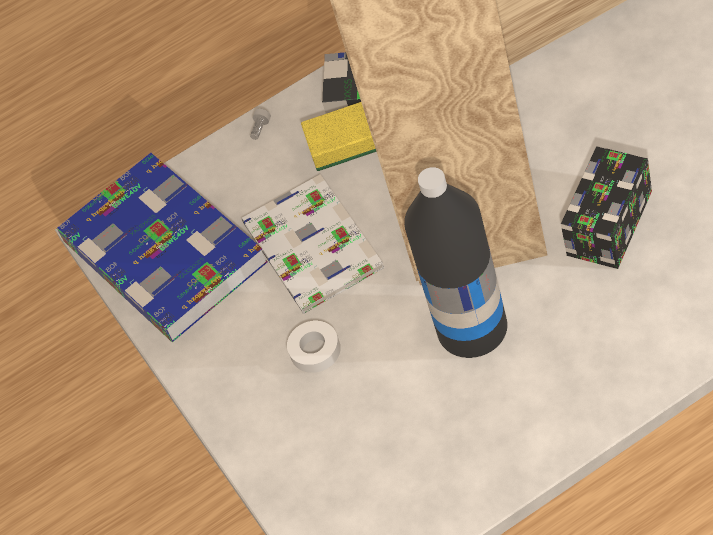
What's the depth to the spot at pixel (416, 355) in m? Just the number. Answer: 2.44
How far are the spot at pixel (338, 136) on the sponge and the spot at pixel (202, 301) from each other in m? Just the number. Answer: 0.29
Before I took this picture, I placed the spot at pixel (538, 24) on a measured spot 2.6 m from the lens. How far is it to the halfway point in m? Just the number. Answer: 1.3
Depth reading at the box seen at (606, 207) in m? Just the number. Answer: 2.39
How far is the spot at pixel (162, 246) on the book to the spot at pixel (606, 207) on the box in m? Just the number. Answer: 0.57
